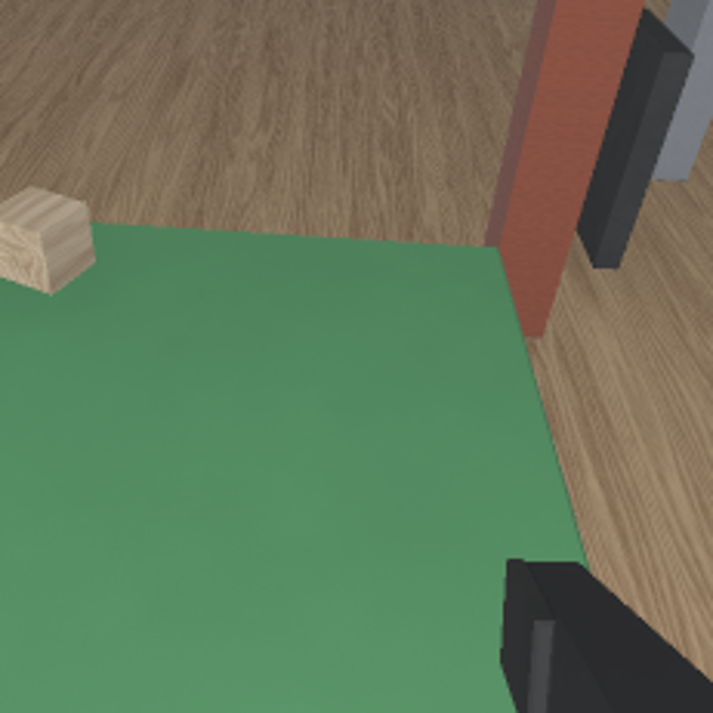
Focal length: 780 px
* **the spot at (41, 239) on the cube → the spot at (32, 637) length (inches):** 5.8
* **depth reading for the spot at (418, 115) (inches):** 110.7
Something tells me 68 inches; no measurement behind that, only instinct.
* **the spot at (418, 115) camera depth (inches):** 110.7
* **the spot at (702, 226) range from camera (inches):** 91.8
